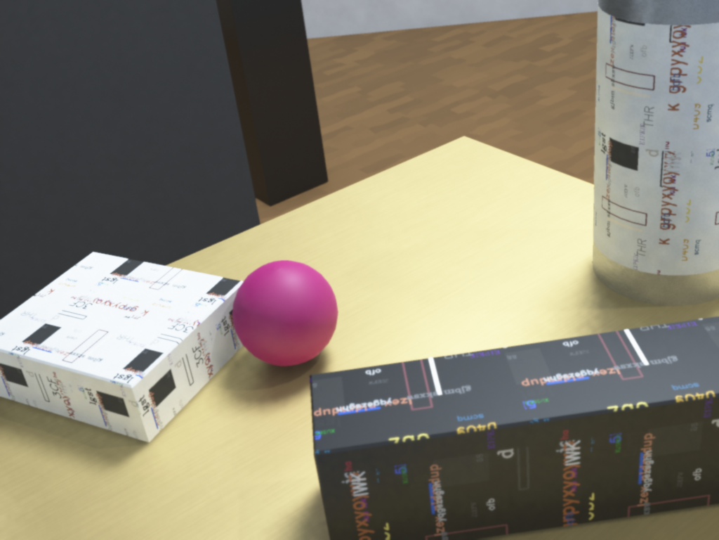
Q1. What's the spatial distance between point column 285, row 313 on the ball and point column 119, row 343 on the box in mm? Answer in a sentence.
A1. It's about 66 mm.

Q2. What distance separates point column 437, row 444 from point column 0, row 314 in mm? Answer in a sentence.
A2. I get 595 mm.

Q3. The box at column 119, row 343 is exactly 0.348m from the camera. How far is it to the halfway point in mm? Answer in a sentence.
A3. That comes to 174 mm.

